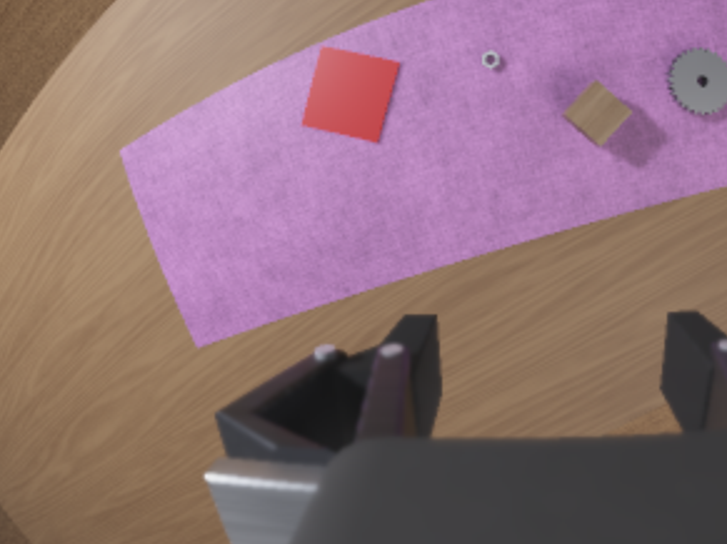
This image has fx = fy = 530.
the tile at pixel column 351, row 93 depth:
0.42 m
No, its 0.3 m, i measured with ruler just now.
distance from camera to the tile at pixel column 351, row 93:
0.3 m
